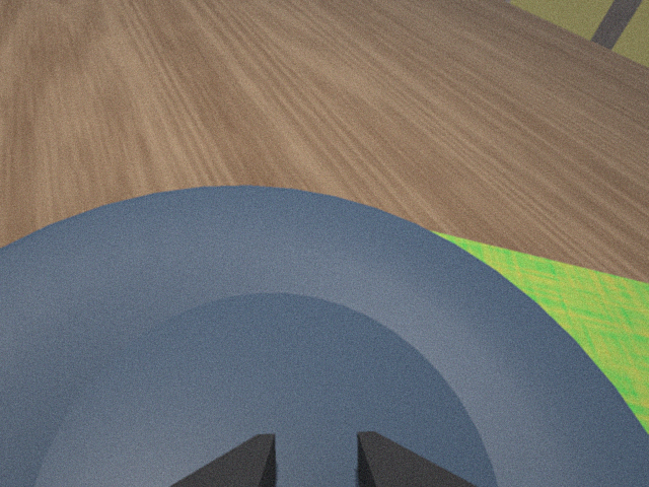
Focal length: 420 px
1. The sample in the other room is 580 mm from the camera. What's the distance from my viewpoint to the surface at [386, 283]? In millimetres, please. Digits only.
187
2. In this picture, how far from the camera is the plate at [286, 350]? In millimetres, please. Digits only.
159
